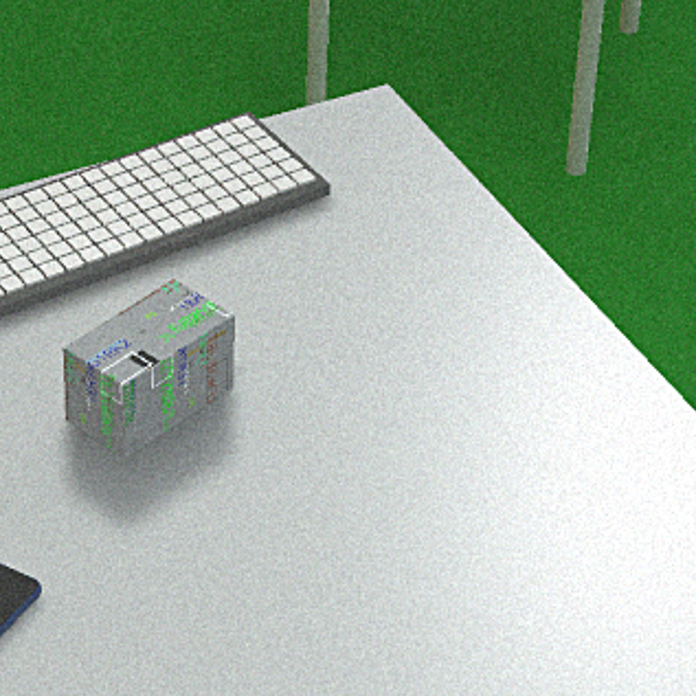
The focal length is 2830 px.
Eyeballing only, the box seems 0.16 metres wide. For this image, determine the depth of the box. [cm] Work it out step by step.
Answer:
Actual span ~ 9.4 cm
Endpoints: (117, 317), (184, 418)
Apparent span = sqrt((184 - 117)**2 + (418 - 317)**2) = 121 px
Depth = focal length * actual span / apparent span = 2830 * 9.4 / 121 = 219.9 cm
